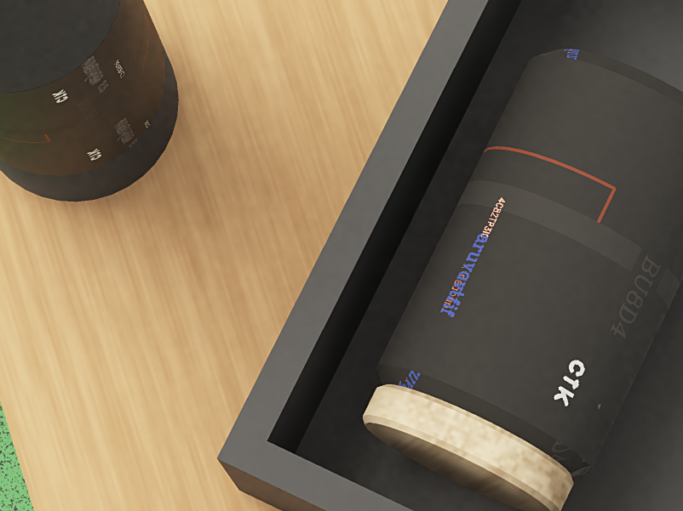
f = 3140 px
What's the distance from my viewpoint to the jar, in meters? 1.065 meters
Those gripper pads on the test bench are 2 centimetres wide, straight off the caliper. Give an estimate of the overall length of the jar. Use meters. 0.159 meters
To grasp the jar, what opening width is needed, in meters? 0.082 meters
